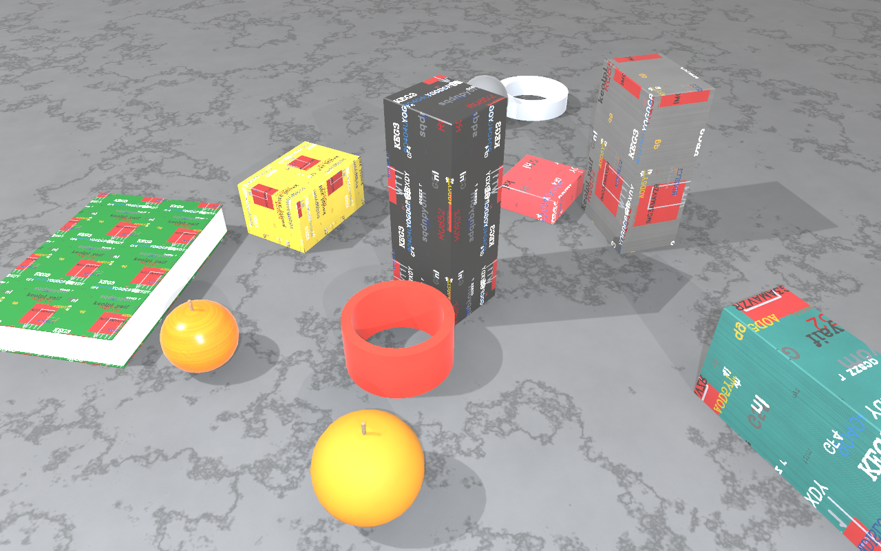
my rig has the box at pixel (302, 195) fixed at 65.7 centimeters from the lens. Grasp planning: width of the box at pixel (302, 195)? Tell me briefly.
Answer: 9.8 centimeters
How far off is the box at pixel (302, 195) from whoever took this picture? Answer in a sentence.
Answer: The answer is 65.7 centimeters.
